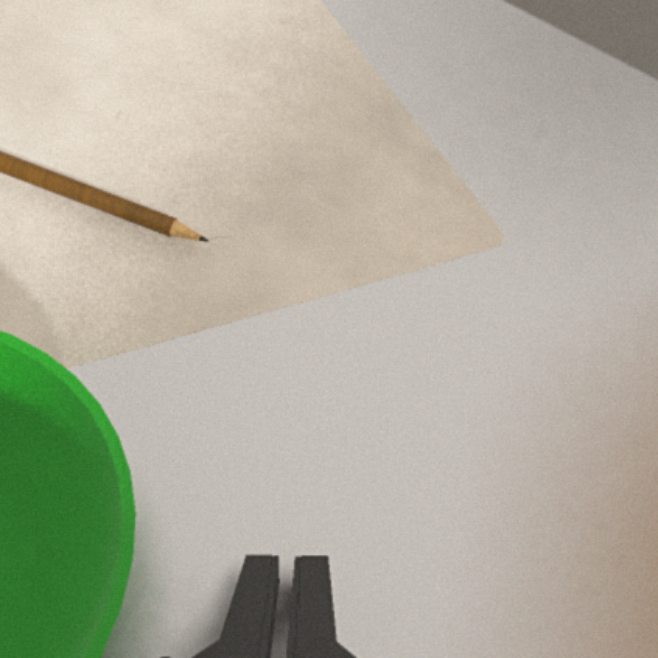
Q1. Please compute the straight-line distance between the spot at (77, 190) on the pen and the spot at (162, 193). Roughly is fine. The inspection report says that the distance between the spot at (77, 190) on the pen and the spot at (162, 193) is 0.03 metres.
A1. 0.03 metres

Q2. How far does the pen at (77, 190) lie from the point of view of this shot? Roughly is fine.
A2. approximately 0.19 metres

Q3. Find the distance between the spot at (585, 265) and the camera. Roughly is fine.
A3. approximately 0.25 metres

